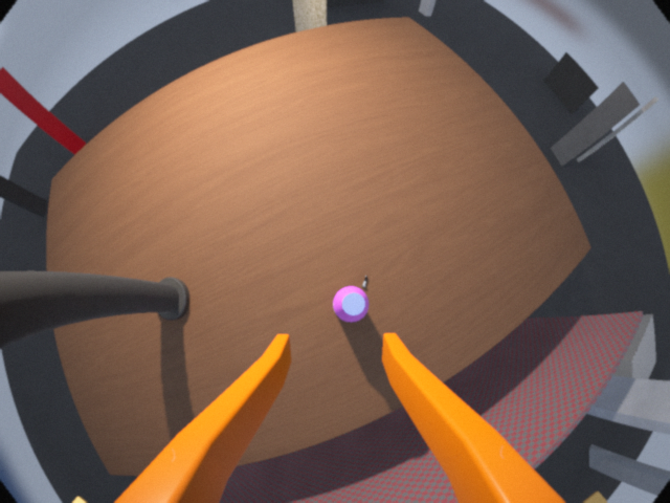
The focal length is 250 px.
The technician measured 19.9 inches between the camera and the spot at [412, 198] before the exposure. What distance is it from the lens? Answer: 19.9 inches.
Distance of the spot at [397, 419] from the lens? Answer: Approx. 30 inches.
